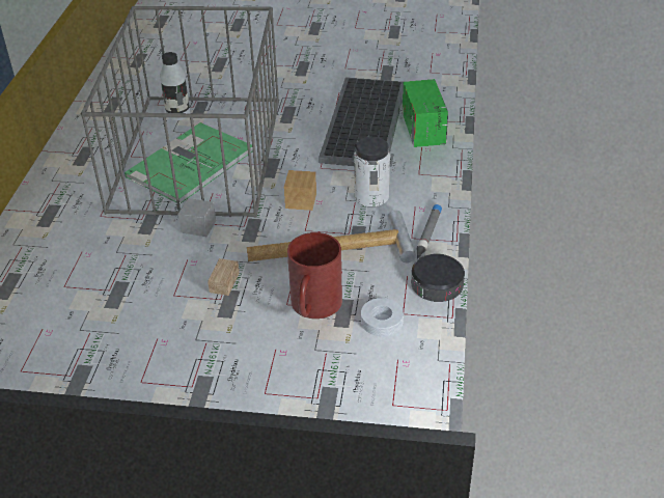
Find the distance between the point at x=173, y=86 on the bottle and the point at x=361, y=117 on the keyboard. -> Approx. 1.2 ft
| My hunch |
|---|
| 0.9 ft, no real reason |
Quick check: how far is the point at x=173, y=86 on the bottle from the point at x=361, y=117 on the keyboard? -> Approx. 1.2 ft
